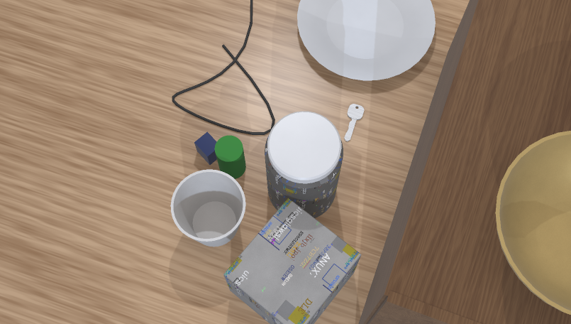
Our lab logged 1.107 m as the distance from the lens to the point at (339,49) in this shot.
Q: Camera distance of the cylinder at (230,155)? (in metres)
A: ~0.976 meters
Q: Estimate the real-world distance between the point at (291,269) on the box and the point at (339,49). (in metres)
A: ~0.383 meters
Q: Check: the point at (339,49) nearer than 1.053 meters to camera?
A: no
